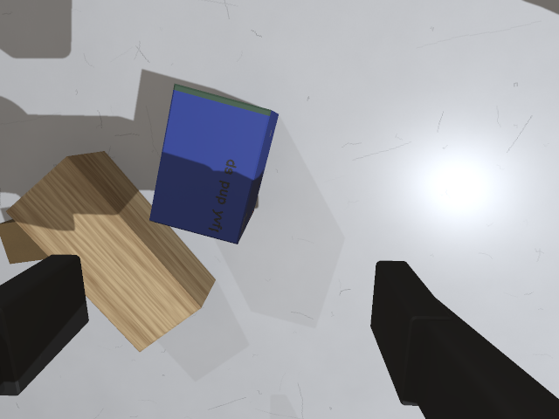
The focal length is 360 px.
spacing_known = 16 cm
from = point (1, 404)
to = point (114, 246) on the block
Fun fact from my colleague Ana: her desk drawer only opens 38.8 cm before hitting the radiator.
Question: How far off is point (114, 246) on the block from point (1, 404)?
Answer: 16 cm

